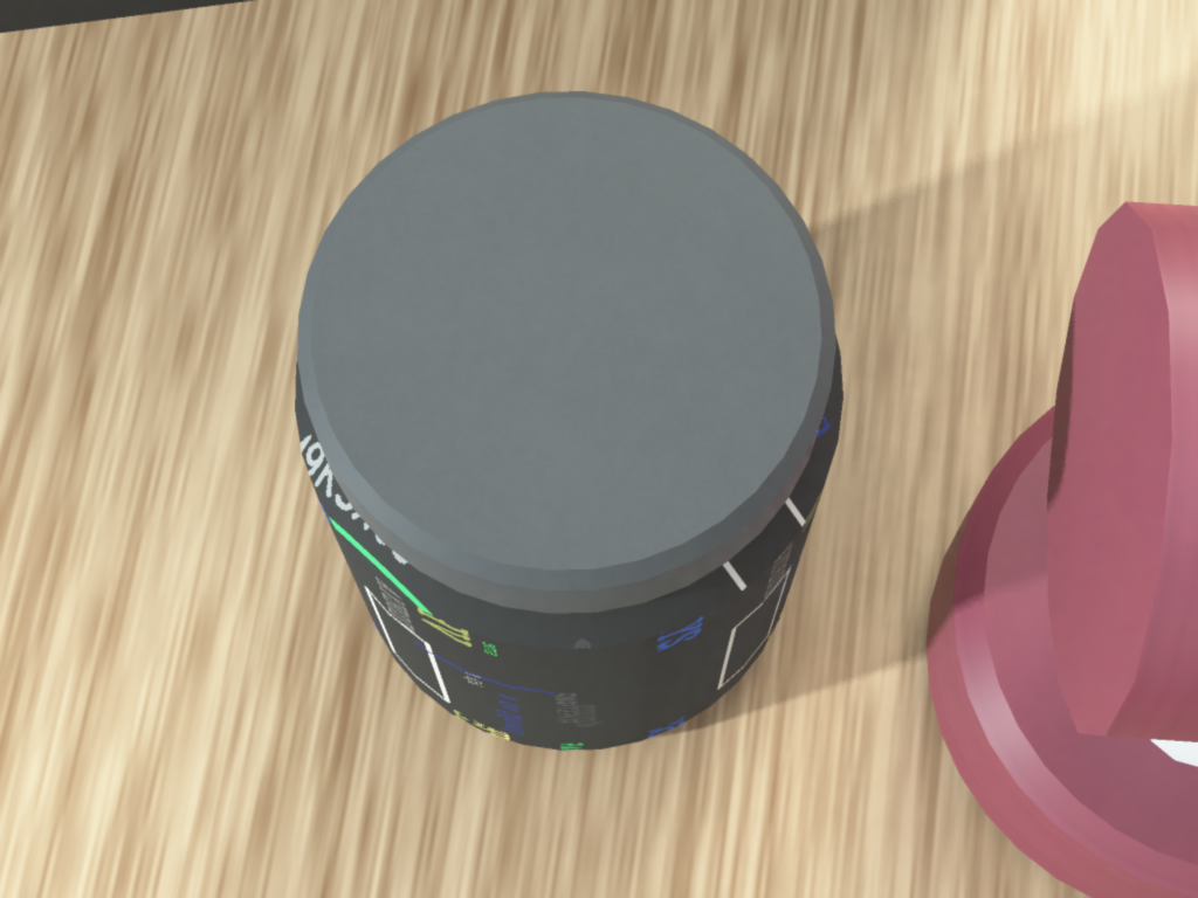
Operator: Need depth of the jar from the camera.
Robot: around 24.7cm
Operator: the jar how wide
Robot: around 7.2cm
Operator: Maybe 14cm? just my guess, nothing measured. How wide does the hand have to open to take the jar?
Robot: around 7.2cm
